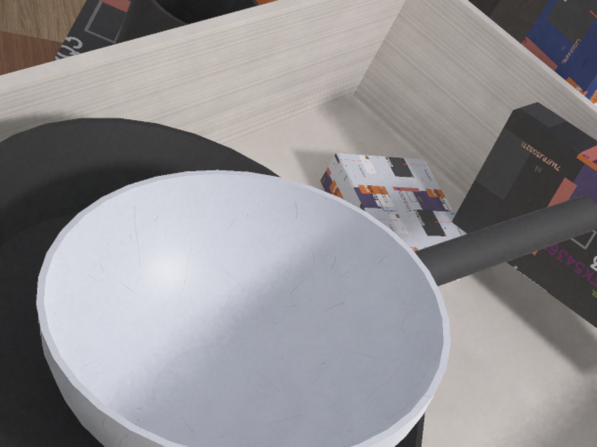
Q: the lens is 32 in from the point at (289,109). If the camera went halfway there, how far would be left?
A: 16 in
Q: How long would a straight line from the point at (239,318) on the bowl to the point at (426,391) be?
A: 4.8 in
